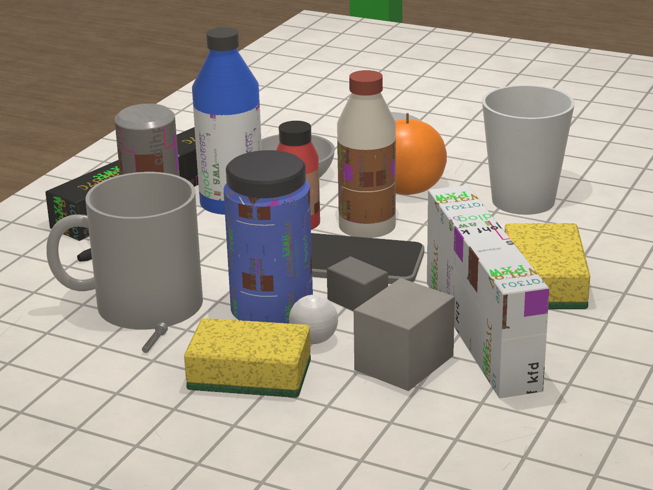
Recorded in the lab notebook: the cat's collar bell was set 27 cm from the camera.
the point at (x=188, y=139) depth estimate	142.4 cm
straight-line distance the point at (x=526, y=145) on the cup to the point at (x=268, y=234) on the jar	30.8 cm
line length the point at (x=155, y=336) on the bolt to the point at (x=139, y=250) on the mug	7.2 cm
